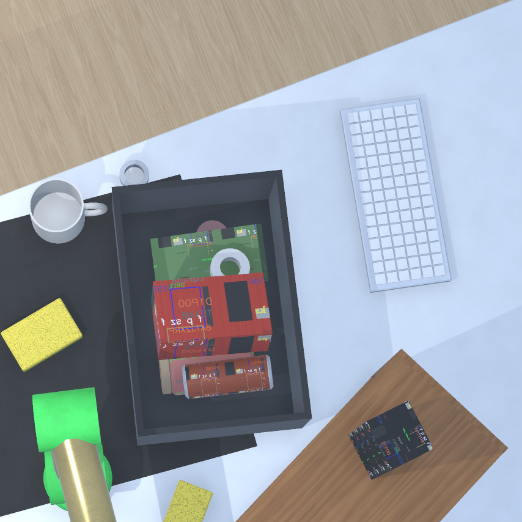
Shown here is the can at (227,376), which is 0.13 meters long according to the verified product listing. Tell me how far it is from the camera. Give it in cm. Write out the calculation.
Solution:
True span = 13.0 cm, as given
Opposite edges: (183, 382), (271, 371)
Span in the image = √((271 − 183)² + (382 − 371)²) = 89 px
Focal length ≈ 1930 px
Distance from the camera = focal length × true span ÷ span in the image = 1930 × 13.0 ÷ 89 = 281.9 cm
